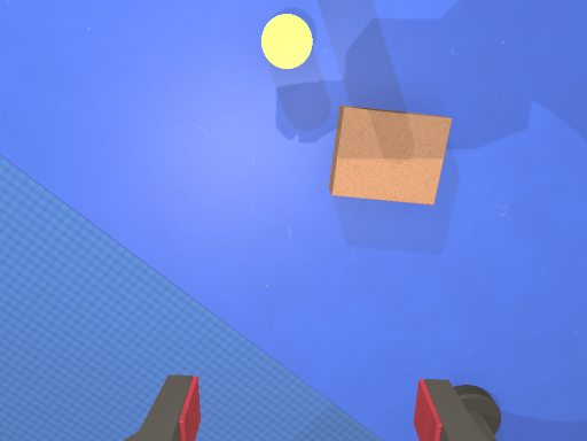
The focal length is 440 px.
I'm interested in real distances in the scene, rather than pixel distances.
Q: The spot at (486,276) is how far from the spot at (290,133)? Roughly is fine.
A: Approximately 28 cm.
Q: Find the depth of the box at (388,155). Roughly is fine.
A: Approximately 44 cm.
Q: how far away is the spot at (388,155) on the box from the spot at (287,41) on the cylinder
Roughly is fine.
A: Approximately 14 cm.
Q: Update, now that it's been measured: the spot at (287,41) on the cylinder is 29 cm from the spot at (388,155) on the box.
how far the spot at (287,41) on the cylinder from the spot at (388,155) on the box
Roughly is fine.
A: 29 cm.
